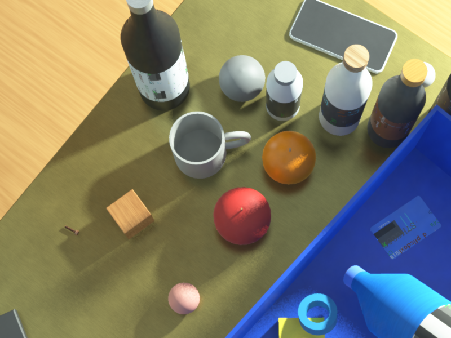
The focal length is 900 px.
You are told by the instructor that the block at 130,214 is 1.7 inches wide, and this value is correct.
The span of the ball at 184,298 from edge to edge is 1.6 inches.
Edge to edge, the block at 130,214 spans 1.7 inches.
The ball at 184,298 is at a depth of 46.8 inches.
